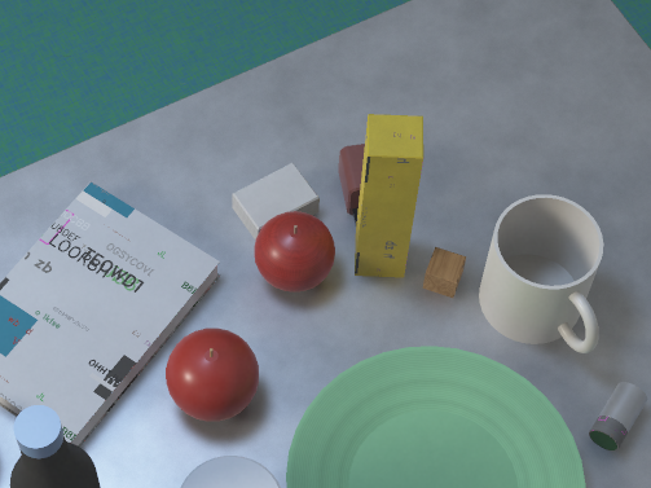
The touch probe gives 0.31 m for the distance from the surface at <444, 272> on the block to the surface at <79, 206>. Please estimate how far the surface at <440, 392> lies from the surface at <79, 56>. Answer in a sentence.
The straight-line distance between the surface at <440, 392> and the surface at <79, 56> is 1.27 m.
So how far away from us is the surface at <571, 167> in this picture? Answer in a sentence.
The depth of the surface at <571, 167> is 1.4 m.
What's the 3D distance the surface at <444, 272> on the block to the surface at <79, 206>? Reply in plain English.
Straight-line distance, the surface at <444, 272> on the block to the surface at <79, 206>: 0.31 m.
